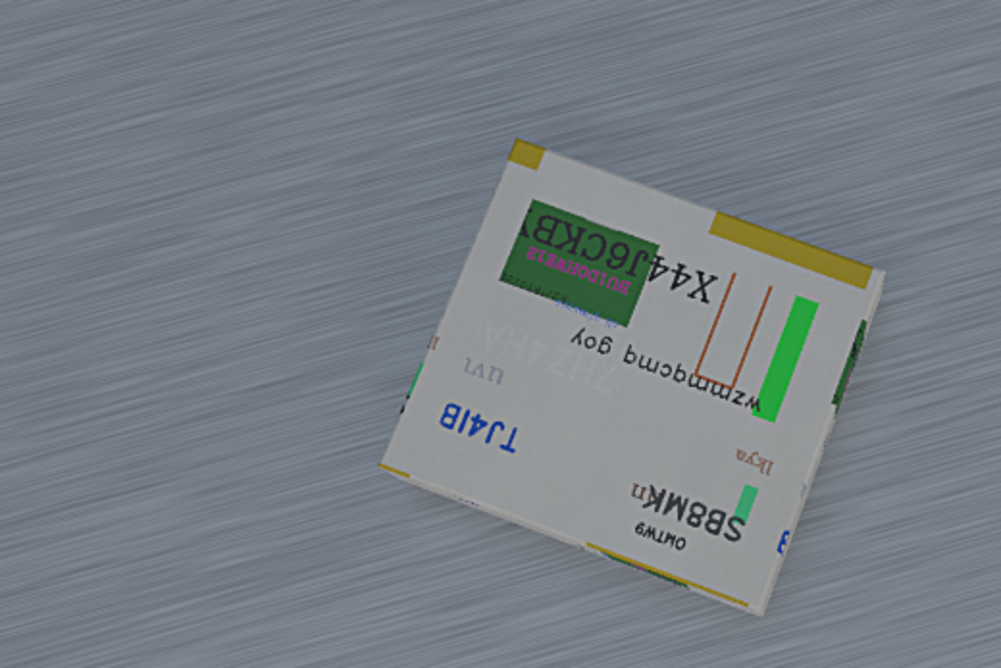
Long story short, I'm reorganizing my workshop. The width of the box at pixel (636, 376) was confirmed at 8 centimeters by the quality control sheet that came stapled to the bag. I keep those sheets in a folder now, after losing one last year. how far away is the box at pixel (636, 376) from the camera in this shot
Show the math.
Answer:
Physical size = 8.0 cm (as stated)
Edges: (447, 303), (825, 445)
Size in pixels = sqrt((825 - 447)^2 + (445 - 303)^2) = 404 px
Focal length ≈ 1990 px
Distance from the camera = focal length * physical size / size in pixels = 1990 * 8.0 / 404 = 39.4 cm
